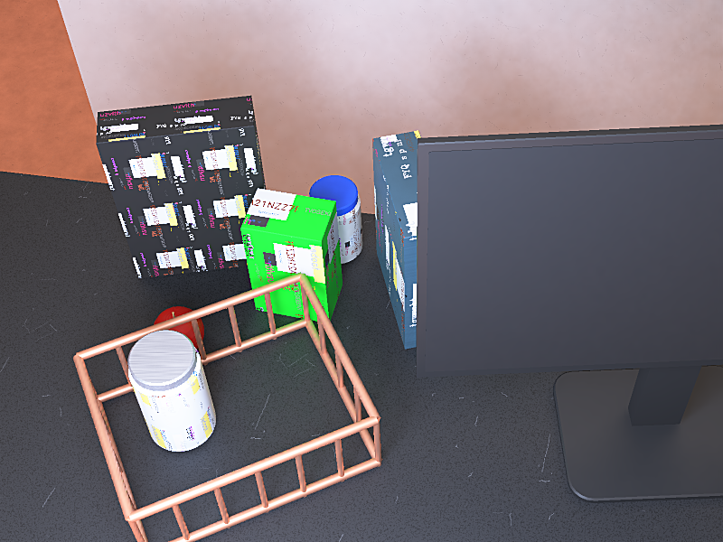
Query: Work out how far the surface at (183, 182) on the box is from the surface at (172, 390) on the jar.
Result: Approx. 27 centimetres
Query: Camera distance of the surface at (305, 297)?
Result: Approx. 130.3 centimetres
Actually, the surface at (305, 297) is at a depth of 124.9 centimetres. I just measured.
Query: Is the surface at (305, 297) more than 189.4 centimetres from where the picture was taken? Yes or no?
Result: No
